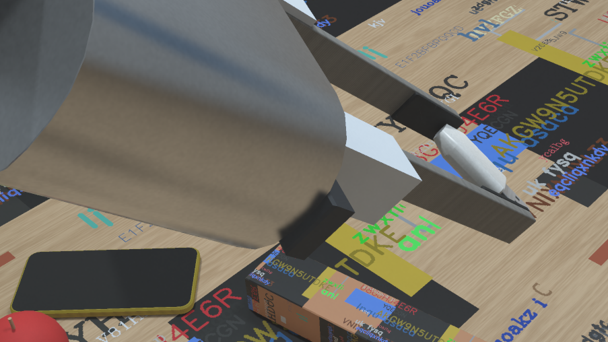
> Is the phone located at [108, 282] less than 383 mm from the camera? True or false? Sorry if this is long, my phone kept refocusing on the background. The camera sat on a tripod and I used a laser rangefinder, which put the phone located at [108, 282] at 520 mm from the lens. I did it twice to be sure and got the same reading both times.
False.
